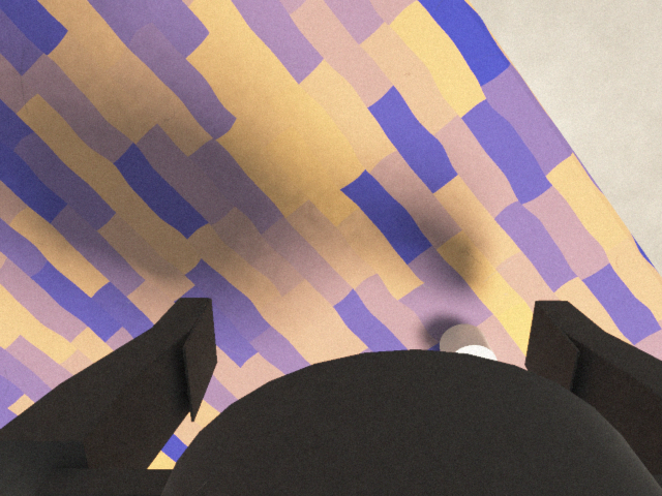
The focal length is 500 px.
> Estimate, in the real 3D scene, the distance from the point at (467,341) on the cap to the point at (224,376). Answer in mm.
approx. 84 mm
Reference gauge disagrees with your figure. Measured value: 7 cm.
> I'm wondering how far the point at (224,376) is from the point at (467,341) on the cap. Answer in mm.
70 mm
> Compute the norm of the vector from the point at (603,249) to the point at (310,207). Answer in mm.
approx. 77 mm
